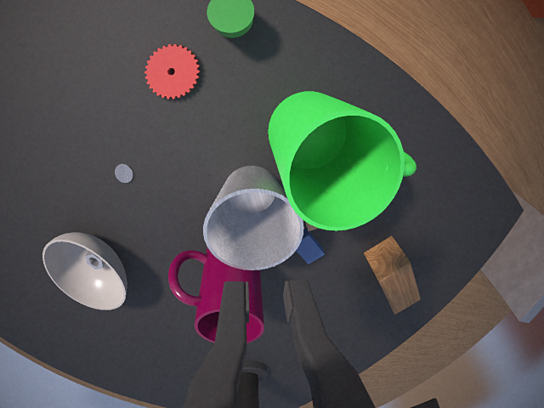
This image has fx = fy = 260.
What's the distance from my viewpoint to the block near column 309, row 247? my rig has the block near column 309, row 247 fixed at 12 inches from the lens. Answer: 12 inches
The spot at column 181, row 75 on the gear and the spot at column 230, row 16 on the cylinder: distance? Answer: 2.8 inches
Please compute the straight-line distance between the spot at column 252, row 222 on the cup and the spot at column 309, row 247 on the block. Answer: 3.2 inches
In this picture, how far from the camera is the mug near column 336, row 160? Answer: 10.1 inches
